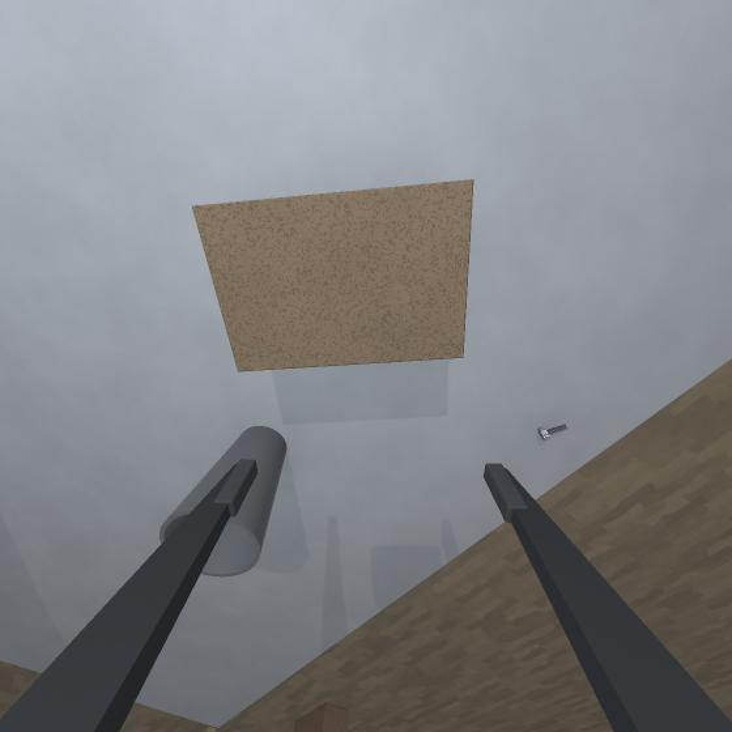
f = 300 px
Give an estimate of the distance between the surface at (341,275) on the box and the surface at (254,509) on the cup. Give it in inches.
6.4 inches
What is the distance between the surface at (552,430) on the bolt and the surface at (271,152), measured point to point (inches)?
About 12 inches, straight-line.
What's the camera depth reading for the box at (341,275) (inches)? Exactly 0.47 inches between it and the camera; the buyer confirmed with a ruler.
Roughly 6 inches. The 0.47 inches figure must have the wrong number or unit.
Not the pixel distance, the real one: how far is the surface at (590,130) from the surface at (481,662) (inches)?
Roughly 91.5 inches in a straight line.
